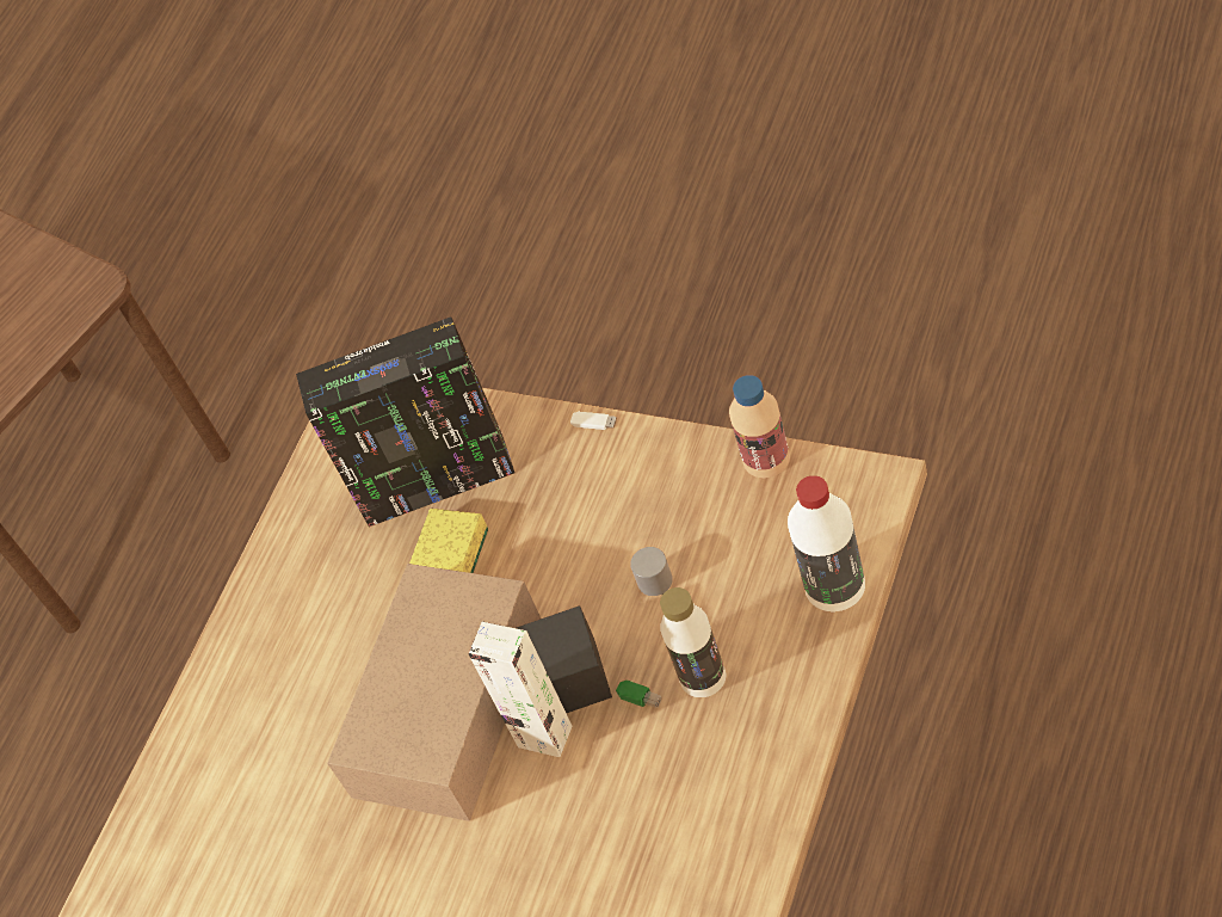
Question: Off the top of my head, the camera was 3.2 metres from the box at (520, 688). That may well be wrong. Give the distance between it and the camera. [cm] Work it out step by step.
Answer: True size: about 5.8 cm
Edge pixels: (494, 702), (547, 675)
Size in the image = sqrt((547 - 494)^2 + (702 - 675)^2) = 59 px
Focal length: about 2070 px
Depth = focal length * true size / size in the image = 2070 * 5.8 / 59 = 203.5 cm
